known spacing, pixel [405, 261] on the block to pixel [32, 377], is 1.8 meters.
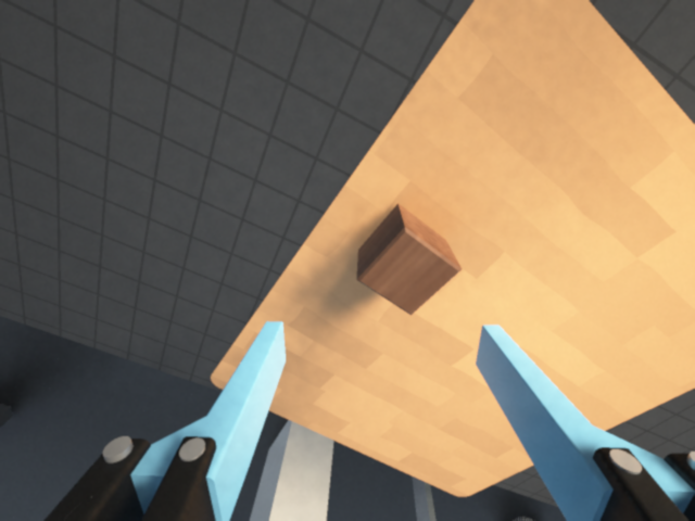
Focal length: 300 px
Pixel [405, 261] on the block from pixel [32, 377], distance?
1.8 meters.
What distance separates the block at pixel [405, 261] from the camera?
0.105 meters.
